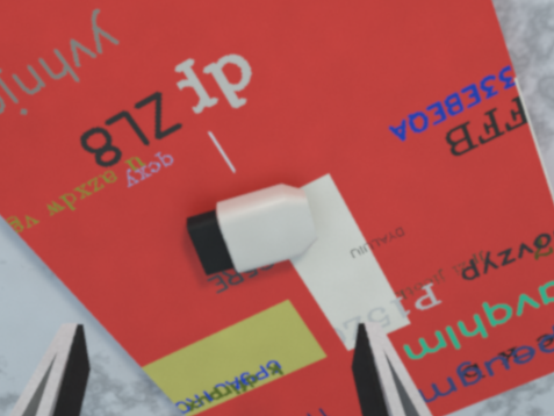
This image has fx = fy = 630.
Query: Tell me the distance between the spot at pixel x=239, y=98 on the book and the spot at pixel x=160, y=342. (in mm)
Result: About 95 mm.
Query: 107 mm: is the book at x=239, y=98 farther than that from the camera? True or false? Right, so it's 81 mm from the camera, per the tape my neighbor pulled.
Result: False.
